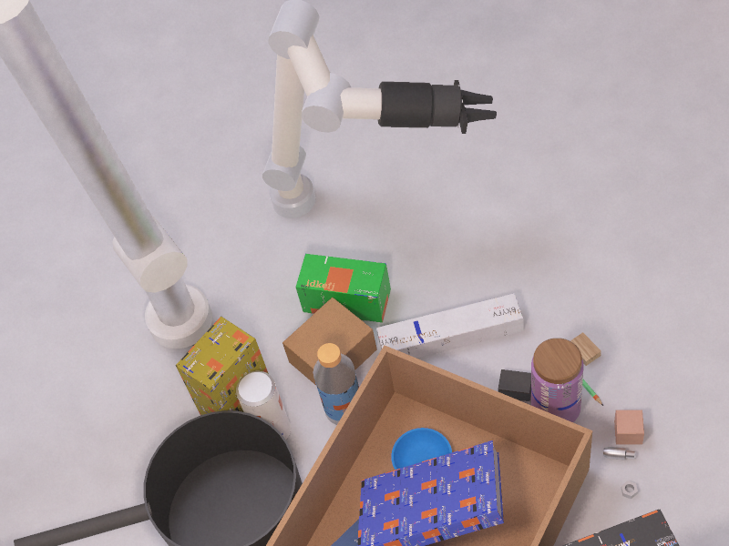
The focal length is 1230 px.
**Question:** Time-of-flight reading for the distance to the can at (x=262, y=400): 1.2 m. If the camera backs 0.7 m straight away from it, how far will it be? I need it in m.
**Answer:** 1.9

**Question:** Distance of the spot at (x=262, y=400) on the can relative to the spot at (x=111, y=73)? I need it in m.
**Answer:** 0.6

